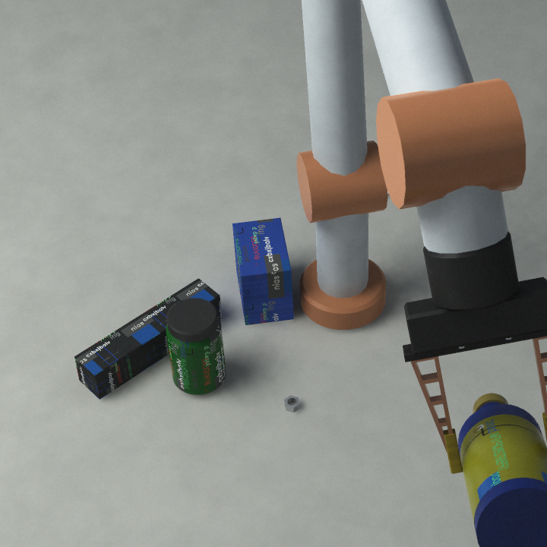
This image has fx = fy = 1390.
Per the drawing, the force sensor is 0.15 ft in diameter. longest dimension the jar Around 0.4 ft.
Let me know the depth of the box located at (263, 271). Around 5.2 ft.
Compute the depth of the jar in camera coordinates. Around 4.9 ft.
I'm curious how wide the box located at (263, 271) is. Around 0.2 ft.
